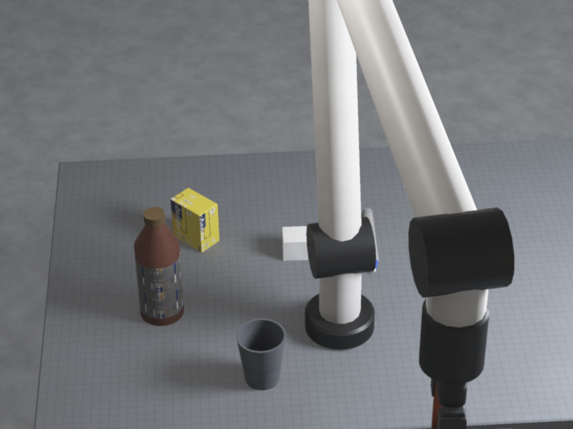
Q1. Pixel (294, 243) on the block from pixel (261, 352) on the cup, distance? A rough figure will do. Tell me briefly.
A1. roughly 0.3m

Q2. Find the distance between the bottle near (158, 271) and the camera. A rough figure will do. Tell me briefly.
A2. Maybe 2.1m.

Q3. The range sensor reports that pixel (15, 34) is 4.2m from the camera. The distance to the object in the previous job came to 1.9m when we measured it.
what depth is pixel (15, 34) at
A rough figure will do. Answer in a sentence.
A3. I'll go with the given 4.2m.

